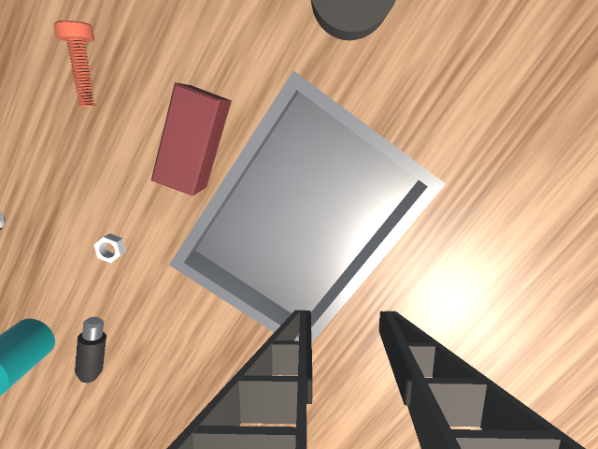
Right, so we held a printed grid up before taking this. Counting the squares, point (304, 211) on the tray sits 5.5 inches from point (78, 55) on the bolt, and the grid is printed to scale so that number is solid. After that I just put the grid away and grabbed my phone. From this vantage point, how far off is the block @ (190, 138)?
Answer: 7.3 inches.
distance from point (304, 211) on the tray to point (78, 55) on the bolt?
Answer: 5.5 inches.
